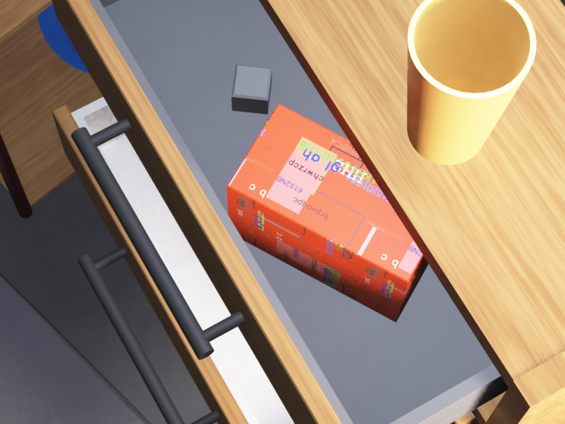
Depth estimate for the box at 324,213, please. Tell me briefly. Estimated at 83.5 cm.
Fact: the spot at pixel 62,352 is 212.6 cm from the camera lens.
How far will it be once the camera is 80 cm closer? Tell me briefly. It works out to 132.6 cm.
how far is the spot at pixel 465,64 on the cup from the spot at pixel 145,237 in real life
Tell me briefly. It comes to 21.6 cm.
